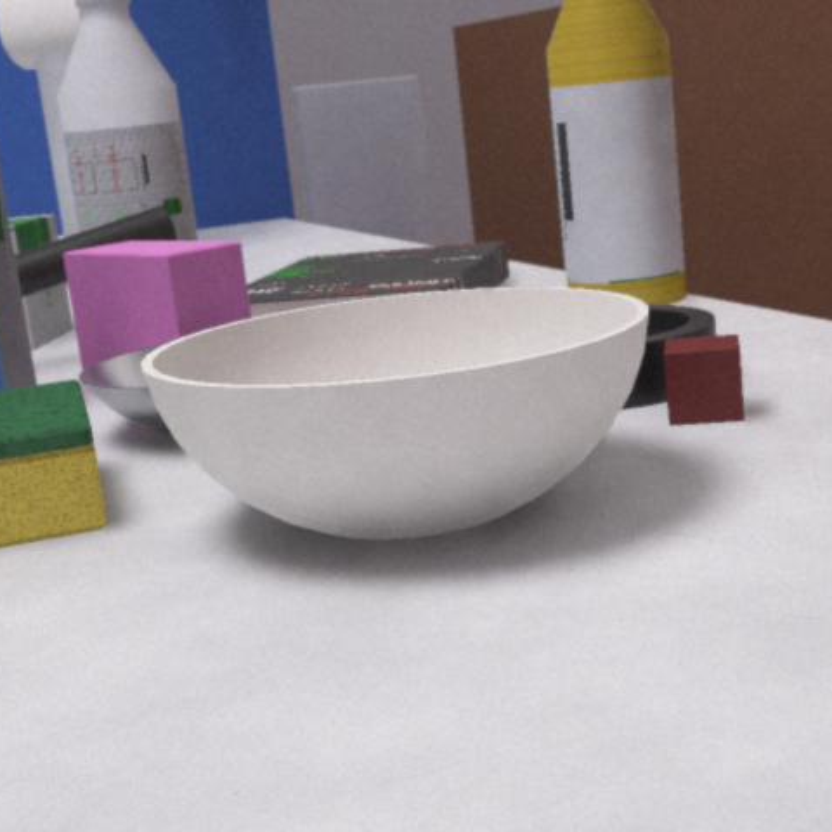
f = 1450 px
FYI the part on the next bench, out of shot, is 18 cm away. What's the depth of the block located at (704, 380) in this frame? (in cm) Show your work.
Real span ≈ 2.5 cm
Edges: (665, 382), (740, 377)
Span in pixels = sqrt((740 - 665)^2 + (382 - 377)^2) = 75 px
Distance = focal length * real span / span in pixels = 1450 * 2.5 / 75 = 48.3 cm
